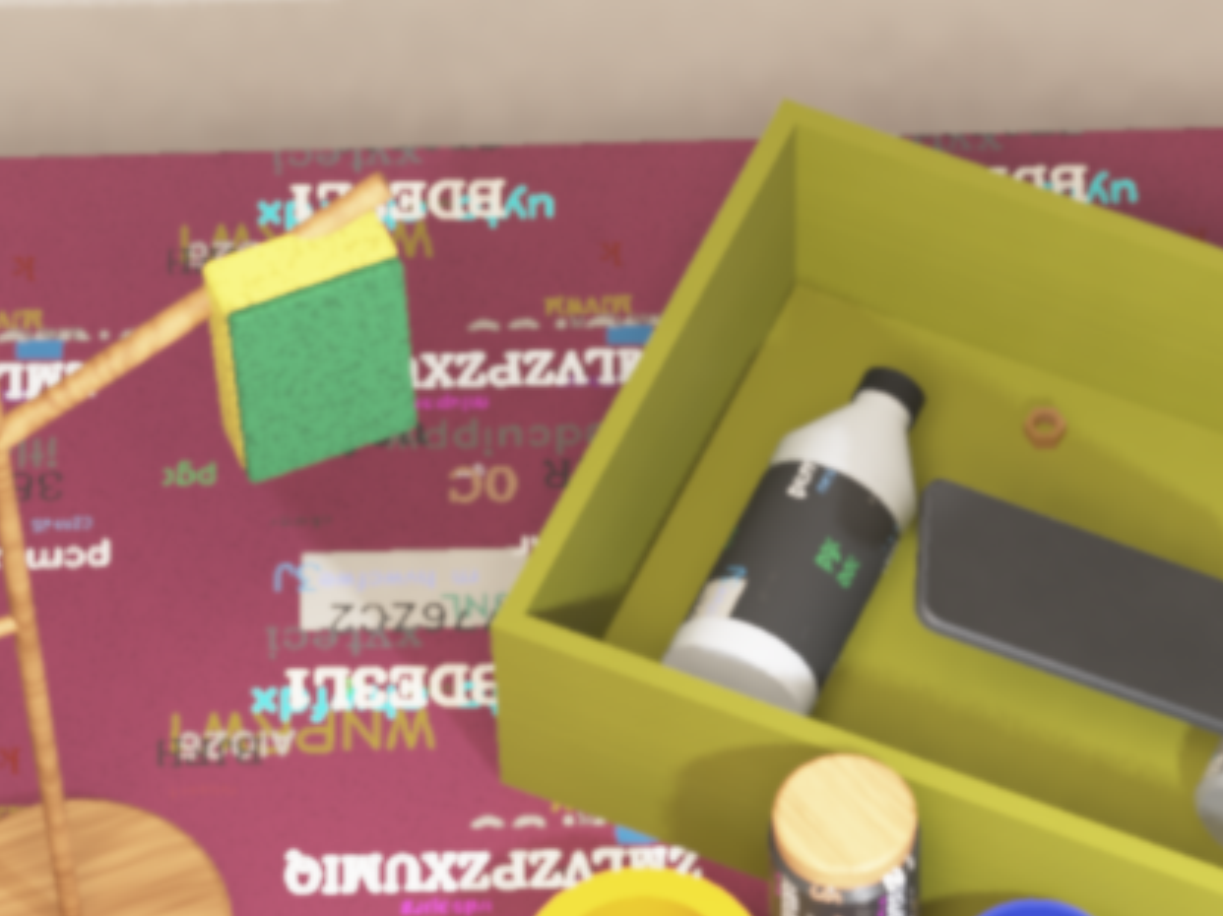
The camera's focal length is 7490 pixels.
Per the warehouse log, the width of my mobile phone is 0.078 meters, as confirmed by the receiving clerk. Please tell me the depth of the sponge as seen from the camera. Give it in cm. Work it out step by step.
Physical size: about 7.4 cm
Opposite edges: (218, 375), (405, 319)
Apparent size = sqrt((405 - 218)^2 + (375 - 319)^2) = 195 px
Distance = focal length * physical size / apparent size = 7490 * 7.4 / 195 = 284.2 cm
